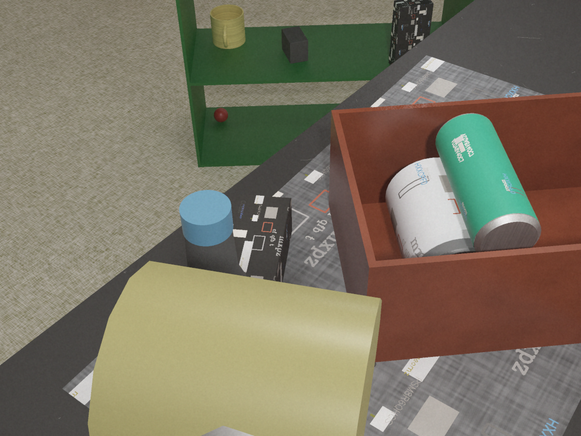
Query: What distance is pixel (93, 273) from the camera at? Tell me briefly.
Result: Close to 68.8 inches.
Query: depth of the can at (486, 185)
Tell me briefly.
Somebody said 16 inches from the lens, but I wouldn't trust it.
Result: Close to 22.6 inches.
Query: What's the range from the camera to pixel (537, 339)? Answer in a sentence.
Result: Pixel (537, 339) sits about 24.2 inches away.
